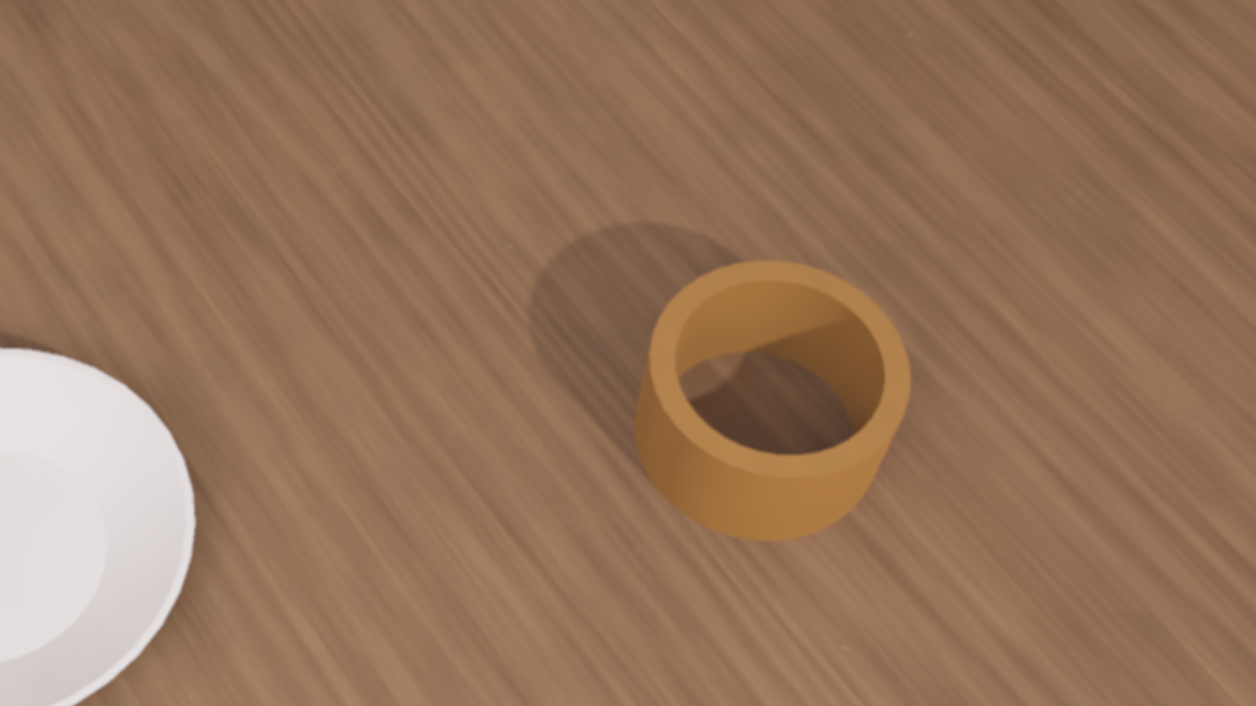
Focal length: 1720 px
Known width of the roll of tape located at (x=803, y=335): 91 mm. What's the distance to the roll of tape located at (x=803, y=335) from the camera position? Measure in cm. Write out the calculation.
True size ≈ 9.1 cm (from the question)
Edge pixels: (653, 343), (882, 457)
Size in the image = √((882 - 653)² + (457 - 343)²) = 256 px
Distance from the camera = focal length · true size / size in the image = 1720 · 9.1 / 256 = 61.1 cm
